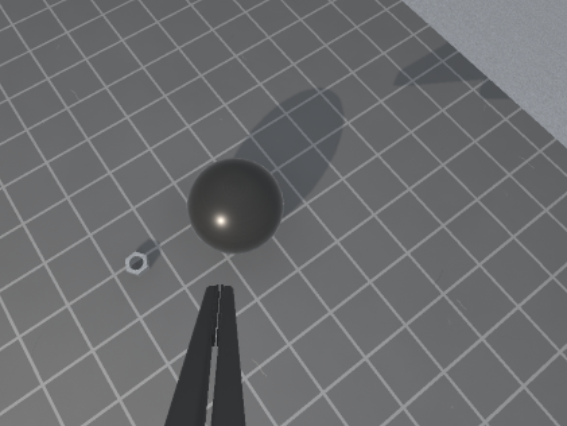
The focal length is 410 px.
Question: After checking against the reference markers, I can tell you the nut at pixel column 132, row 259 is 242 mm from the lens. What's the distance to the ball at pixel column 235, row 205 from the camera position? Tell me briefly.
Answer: It's 207 mm away.

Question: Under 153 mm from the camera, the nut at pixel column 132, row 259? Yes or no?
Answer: No

